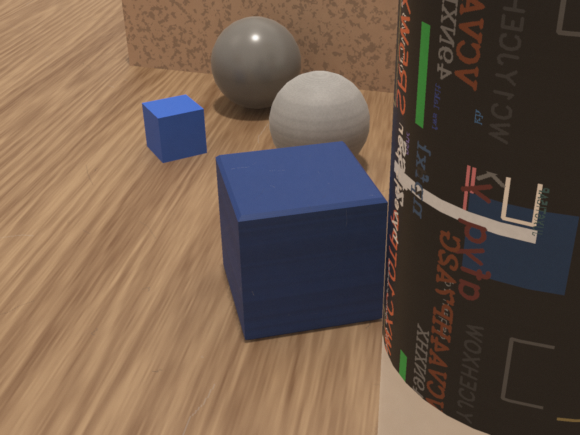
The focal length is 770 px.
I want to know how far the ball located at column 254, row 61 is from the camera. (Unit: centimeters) 34.6
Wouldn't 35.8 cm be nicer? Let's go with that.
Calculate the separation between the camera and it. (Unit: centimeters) 34.6
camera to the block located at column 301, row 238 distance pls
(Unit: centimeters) 20.6
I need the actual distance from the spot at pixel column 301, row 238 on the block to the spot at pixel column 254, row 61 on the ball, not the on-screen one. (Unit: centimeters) 16
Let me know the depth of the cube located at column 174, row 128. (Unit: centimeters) 31.8
